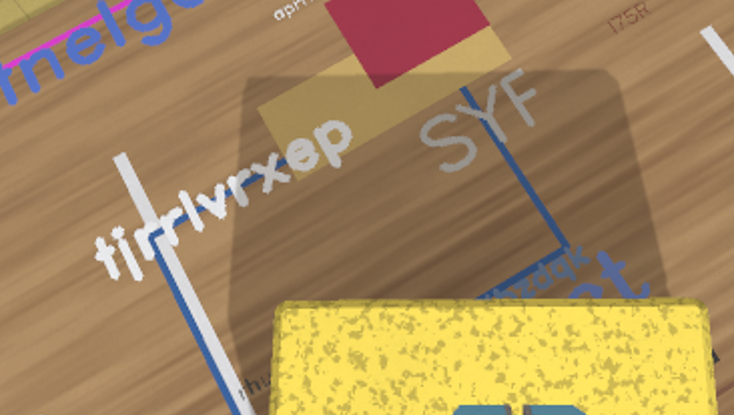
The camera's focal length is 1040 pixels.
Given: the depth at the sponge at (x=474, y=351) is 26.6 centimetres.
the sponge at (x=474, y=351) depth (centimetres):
26.6
